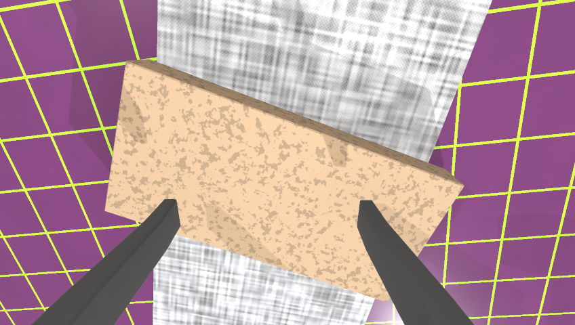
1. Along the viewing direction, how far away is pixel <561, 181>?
The depth at pixel <561, 181> is 21 cm.
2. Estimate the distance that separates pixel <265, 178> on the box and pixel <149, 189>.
Between pixel <265, 178> on the box and pixel <149, 189>, the distance is 8 cm.
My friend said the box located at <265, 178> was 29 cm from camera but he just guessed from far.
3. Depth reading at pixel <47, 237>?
Relative to the camera, pixel <47, 237> sits at a depth of 26 cm.
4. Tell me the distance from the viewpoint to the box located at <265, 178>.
The z-distance from the camera to the box located at <265, 178> is 19 cm.
